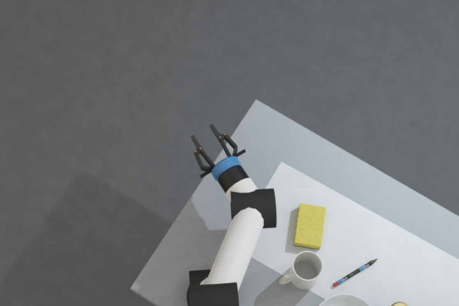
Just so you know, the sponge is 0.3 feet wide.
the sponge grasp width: 0.3 feet.
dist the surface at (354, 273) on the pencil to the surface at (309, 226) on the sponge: 0.7 feet.
